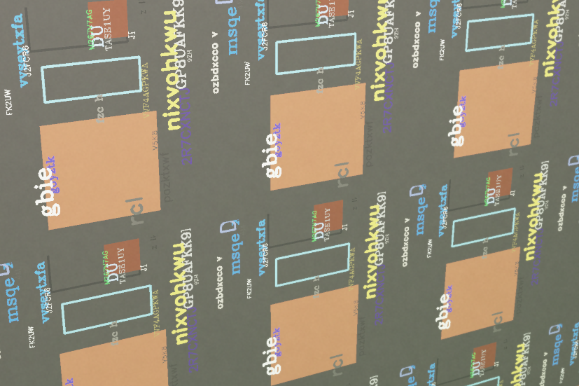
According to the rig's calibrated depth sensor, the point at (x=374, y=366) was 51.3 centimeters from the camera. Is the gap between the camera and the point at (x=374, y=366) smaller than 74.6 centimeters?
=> yes
